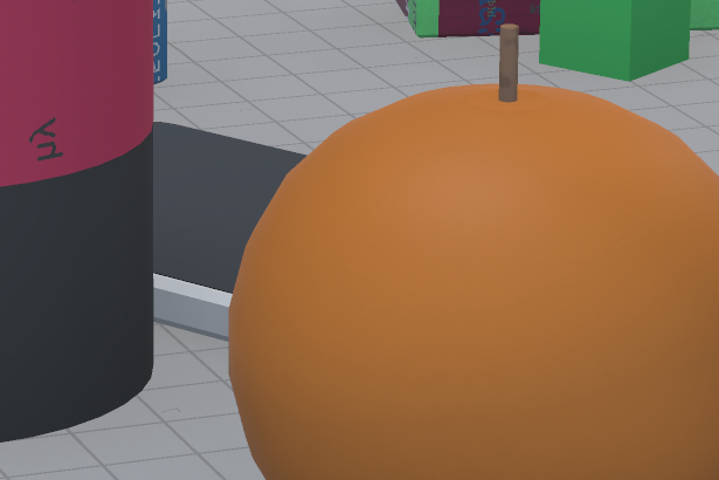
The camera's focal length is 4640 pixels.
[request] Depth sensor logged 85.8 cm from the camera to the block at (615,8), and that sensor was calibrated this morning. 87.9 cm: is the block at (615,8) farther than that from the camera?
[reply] no
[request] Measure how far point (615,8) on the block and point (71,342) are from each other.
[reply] 21.3 cm
